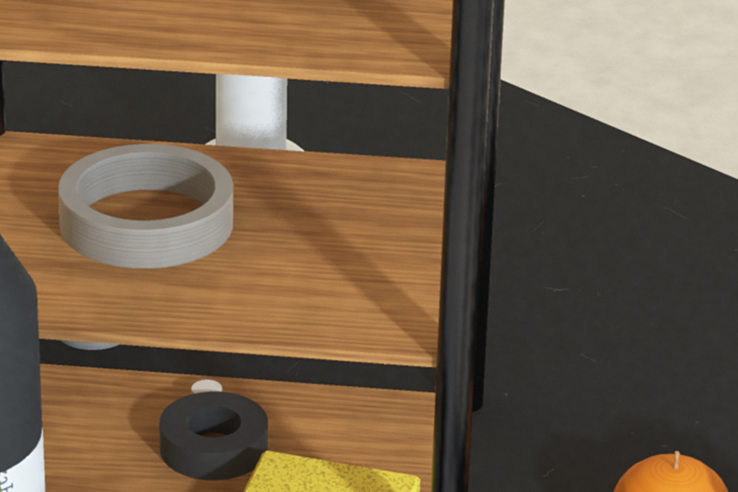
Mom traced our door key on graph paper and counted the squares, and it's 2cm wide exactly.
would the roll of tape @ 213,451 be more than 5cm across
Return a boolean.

true

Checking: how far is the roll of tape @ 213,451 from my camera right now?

157cm

